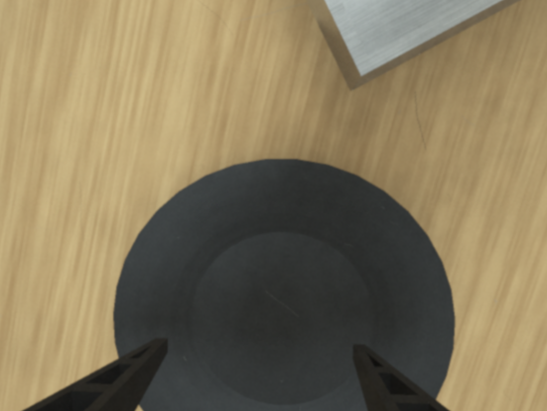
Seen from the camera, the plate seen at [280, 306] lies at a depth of 16.7 cm.
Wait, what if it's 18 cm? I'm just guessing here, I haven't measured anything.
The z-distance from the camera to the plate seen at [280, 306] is 16.7 cm.
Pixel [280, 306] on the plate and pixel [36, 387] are 15.2 cm apart.
